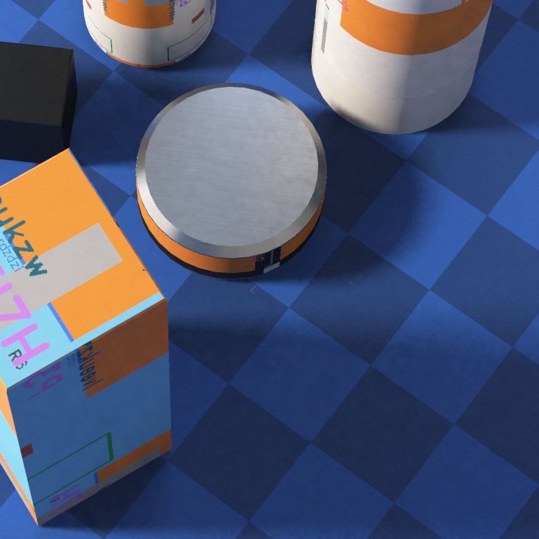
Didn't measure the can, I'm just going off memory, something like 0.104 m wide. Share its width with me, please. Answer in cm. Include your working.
Distance ~ 107.8 cm
Edge pixels: (136, 174), (325, 187)
Size in pixels = sqrt((325 - 136)**2 + (187 - 174)**2) = 189 px
Focal length ~ 2430 px
Actual size = distance * size in pixels / focal length = 107.8 * 189 / 2430 = 8.4 cm
